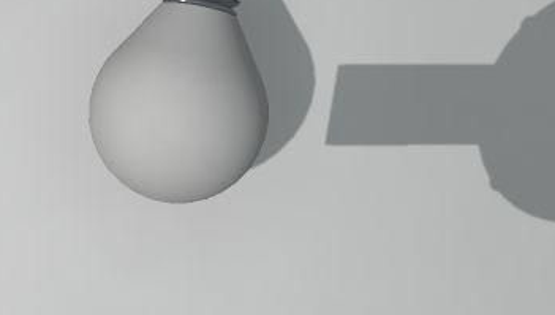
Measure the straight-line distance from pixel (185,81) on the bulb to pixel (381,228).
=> 10.8 cm.
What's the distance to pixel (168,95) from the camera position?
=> 27.3 cm.
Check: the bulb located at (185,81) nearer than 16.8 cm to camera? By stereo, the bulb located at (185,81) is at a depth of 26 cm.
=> Nope.
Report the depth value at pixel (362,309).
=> 32.7 cm.
